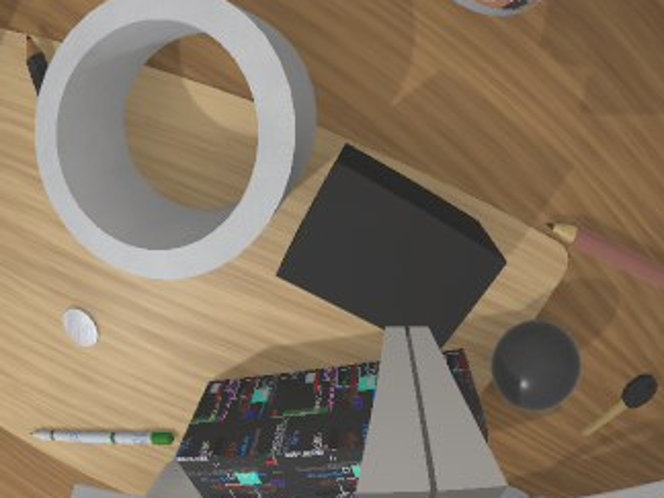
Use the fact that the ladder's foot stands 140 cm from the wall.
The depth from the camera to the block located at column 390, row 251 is 13.6 cm.
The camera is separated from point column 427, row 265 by 13.7 cm.
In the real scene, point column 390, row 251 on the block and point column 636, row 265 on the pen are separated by 12.6 cm, point to point.
